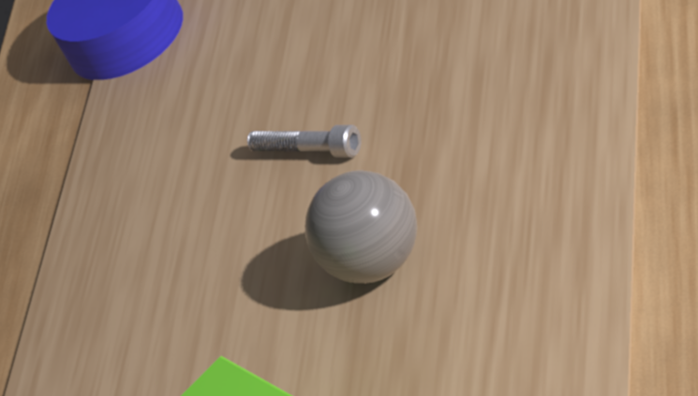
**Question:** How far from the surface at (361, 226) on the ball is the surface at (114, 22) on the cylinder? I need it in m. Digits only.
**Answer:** 0.215

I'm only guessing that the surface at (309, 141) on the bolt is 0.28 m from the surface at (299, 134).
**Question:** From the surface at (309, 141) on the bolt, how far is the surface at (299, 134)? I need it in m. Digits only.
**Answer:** 0.006

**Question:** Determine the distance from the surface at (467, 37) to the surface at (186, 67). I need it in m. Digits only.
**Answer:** 0.128

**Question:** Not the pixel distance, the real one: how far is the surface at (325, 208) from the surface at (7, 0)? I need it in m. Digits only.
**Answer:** 2.086

